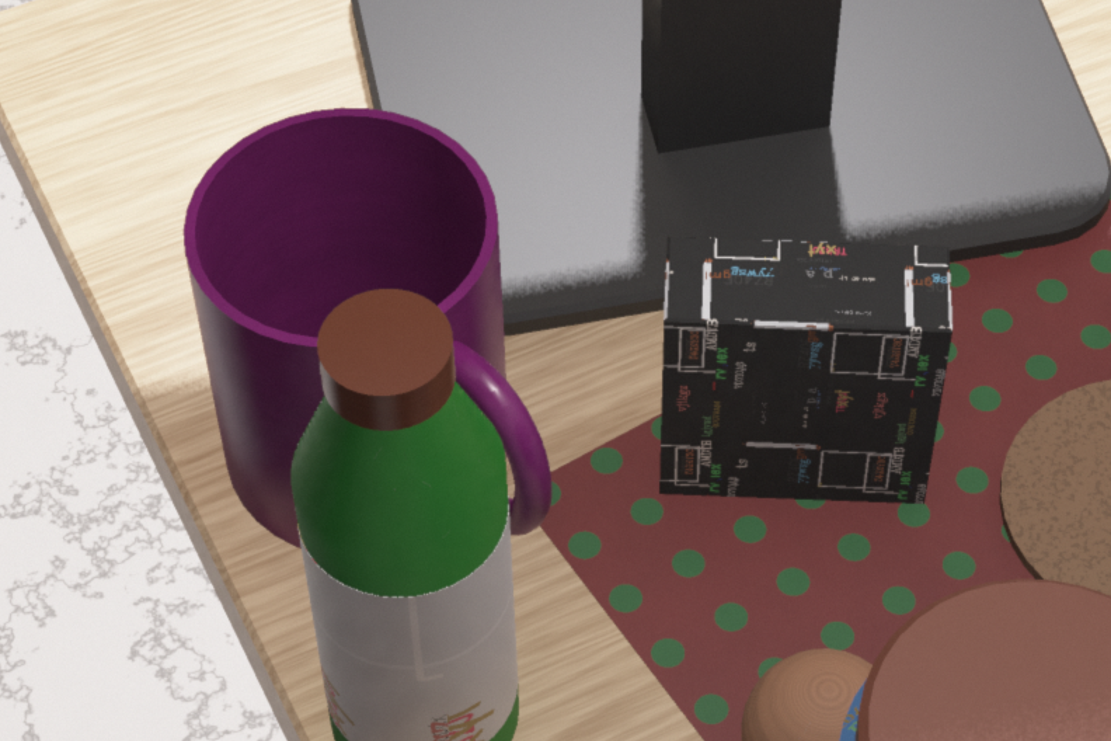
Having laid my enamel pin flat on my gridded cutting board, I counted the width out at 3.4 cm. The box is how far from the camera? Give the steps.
True size ≈ 7.5 cm
Opposite edges: (662, 365), (945, 375)
Size in the image = sqrt((945 - 662)^2 + (375 - 365)^2) = 283 px
Focal length ≈ 2700 px
Distance = focal length * true size / size in the image = 2700 * 7.5 / 283 = 71.6 cm
